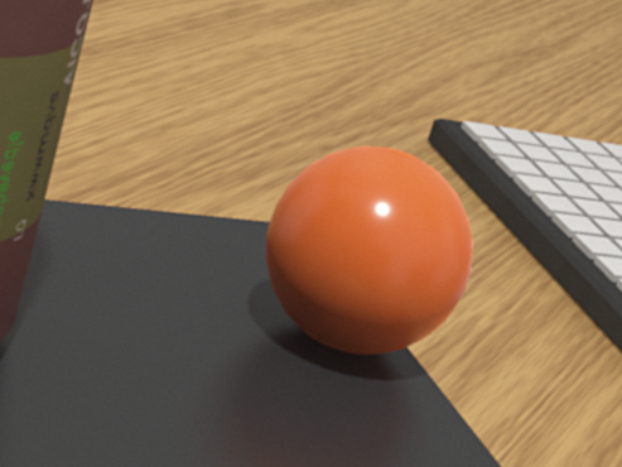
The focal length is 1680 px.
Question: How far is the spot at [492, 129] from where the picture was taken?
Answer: 77.6 cm

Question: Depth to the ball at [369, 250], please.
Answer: 32.6 cm

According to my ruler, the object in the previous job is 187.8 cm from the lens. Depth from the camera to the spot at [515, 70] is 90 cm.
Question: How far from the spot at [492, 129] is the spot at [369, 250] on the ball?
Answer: 43.7 cm

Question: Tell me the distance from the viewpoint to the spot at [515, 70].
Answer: 90 cm

